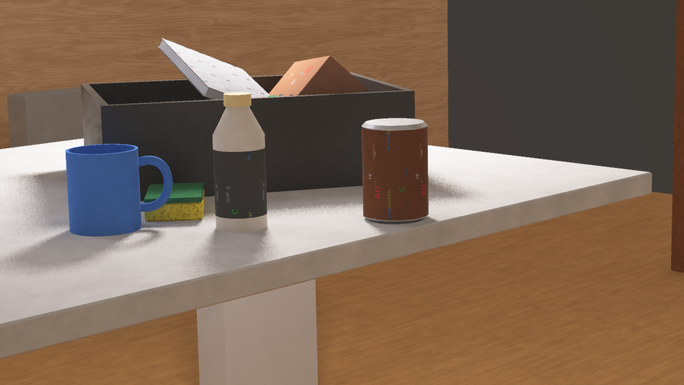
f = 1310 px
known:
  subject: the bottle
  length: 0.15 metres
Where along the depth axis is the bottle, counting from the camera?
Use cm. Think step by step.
Physical span ≈ 15.0 cm (given)
Edges: (236, 92), (242, 231)
Span in the image = √((242 − 236)² + (231 − 92)²) = 139 px
Depth = focal length × physical span ÷ span in the image = 1310 × 15.0 ÷ 139 = 141.4 cm
